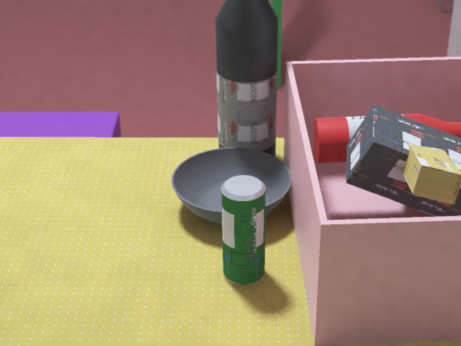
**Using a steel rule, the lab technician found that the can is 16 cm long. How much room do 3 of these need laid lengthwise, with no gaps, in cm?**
48

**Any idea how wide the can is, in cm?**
6

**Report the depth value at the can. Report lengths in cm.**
116

